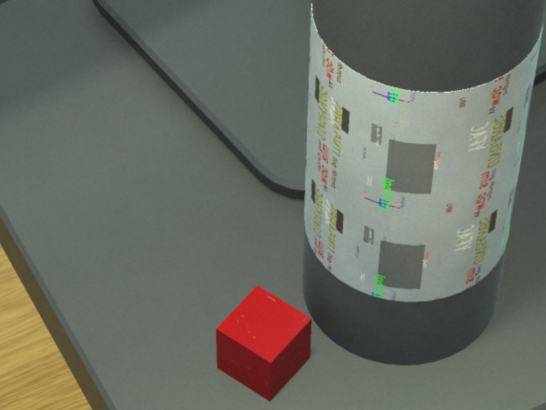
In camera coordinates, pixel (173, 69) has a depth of 806 mm.
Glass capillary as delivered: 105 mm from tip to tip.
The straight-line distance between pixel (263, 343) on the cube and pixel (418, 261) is 67 mm.
